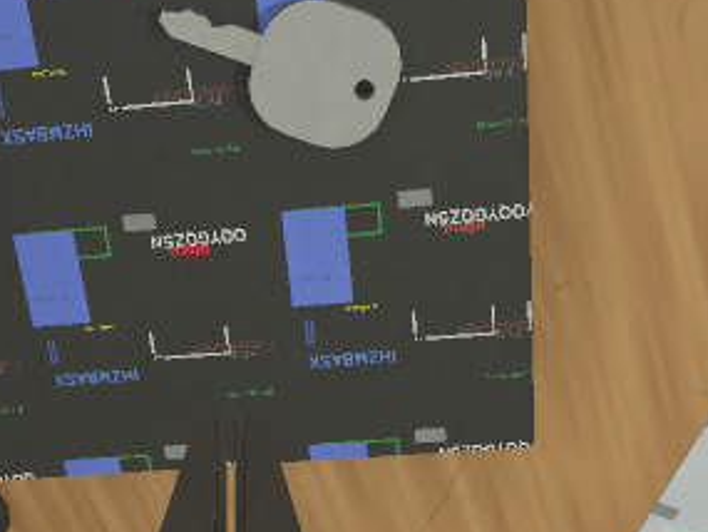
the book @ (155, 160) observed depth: 233 millimetres
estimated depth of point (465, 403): 257 millimetres
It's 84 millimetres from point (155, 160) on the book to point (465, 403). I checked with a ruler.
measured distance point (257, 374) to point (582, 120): 87 millimetres
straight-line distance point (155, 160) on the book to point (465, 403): 84 millimetres
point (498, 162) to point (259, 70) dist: 50 millimetres
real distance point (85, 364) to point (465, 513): 105 millimetres
